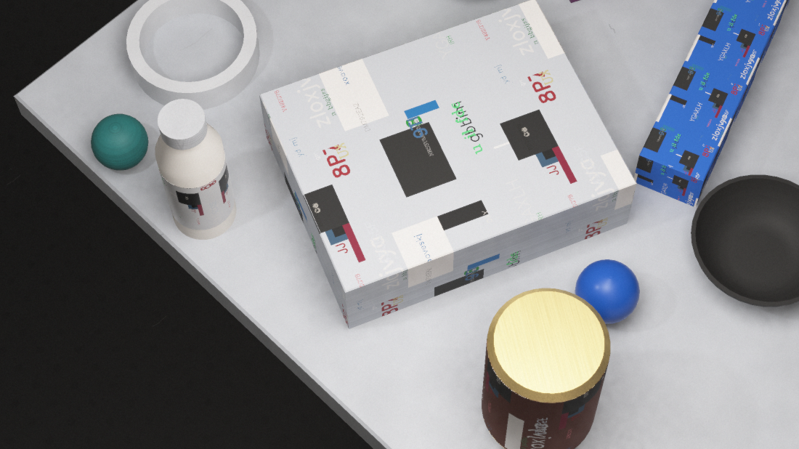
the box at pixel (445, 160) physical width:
21 centimetres
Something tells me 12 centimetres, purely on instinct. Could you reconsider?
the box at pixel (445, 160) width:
21 centimetres
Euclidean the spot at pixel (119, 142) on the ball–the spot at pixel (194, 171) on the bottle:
10 centimetres
